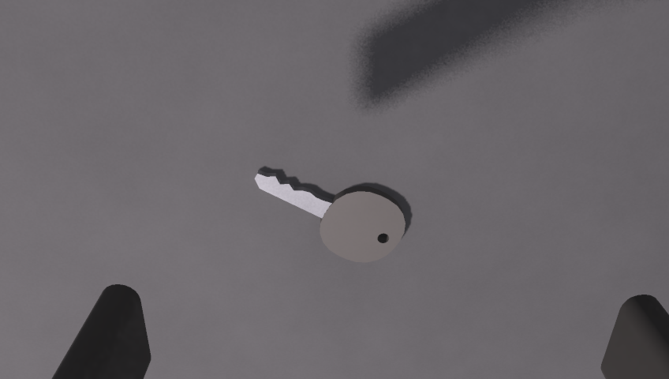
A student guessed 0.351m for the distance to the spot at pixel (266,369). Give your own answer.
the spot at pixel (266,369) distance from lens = 0.225m.
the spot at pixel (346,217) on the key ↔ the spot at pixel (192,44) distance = 0.072m.
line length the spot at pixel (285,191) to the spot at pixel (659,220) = 0.128m.
